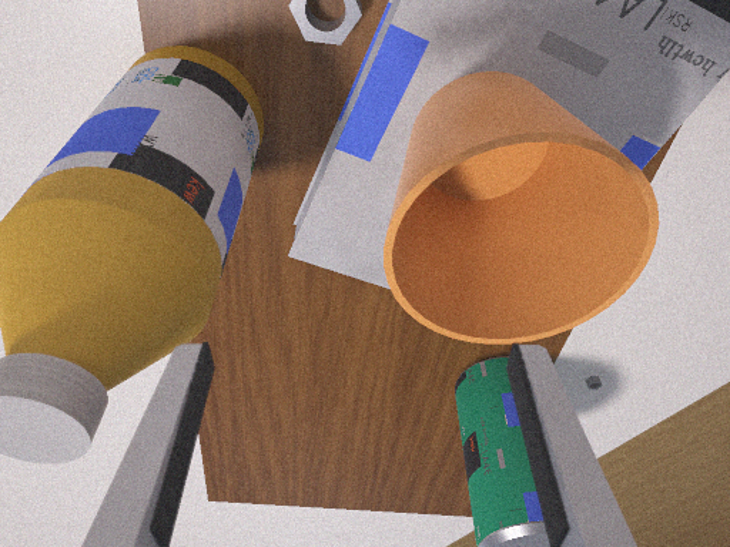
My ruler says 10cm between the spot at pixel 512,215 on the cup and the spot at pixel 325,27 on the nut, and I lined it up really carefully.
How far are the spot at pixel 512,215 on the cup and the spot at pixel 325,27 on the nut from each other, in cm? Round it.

10cm

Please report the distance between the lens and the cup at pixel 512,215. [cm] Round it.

22cm

